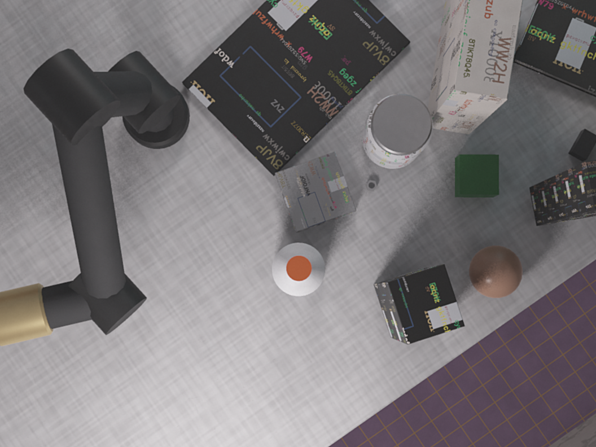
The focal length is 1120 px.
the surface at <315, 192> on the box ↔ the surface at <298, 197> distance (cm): 2
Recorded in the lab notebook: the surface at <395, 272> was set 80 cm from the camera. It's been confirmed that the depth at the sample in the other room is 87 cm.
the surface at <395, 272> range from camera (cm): 80
